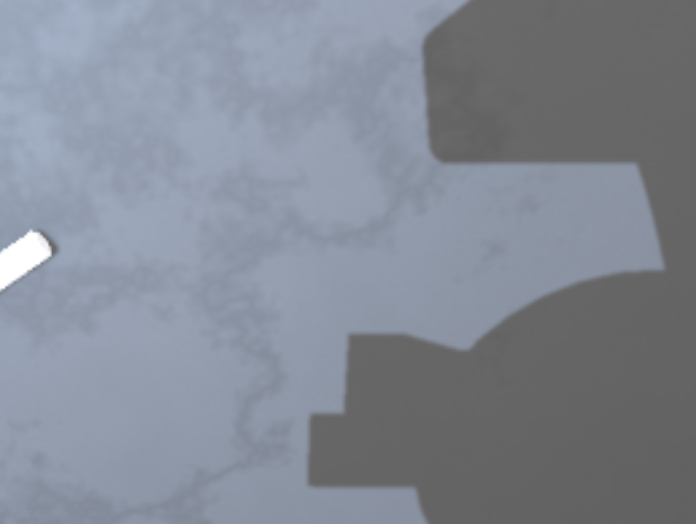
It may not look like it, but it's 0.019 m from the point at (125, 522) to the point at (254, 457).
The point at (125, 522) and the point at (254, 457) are 0.019 m apart.
